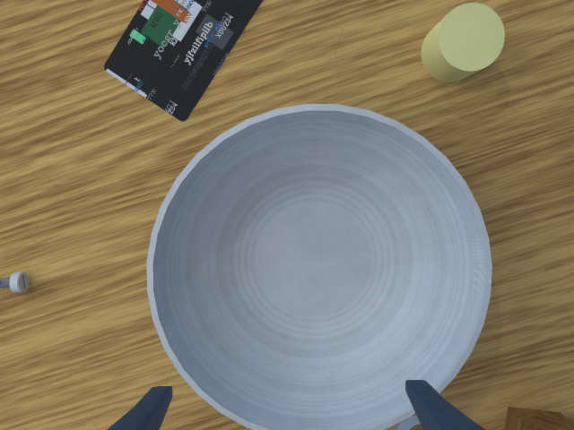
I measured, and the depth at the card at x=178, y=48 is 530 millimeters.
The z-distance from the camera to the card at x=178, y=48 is 530 millimeters.
